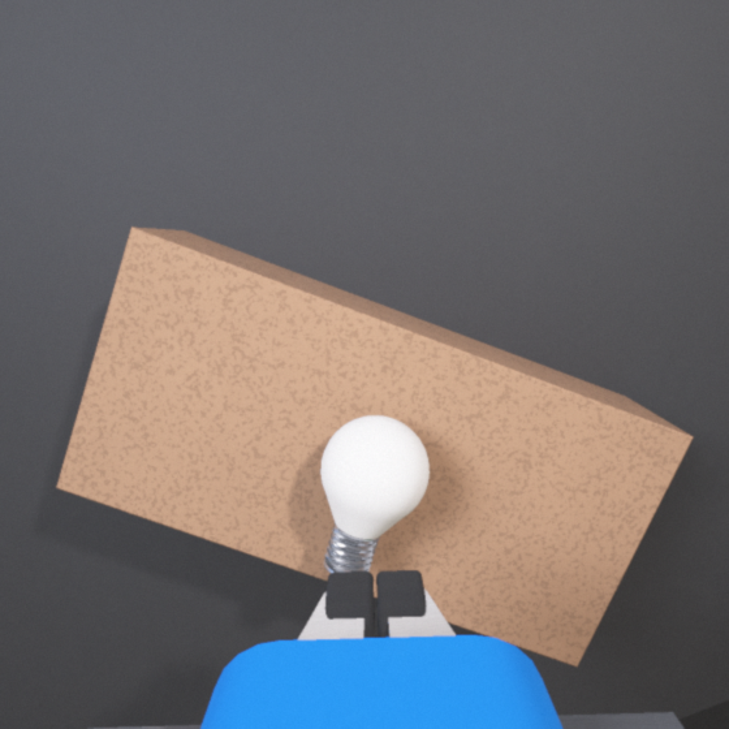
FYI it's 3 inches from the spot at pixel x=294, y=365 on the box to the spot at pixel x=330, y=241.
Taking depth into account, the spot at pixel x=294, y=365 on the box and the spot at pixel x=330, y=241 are 3 inches apart.
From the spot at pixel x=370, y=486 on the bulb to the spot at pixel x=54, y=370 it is 7 inches.
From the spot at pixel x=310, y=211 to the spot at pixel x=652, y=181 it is 5.9 inches.
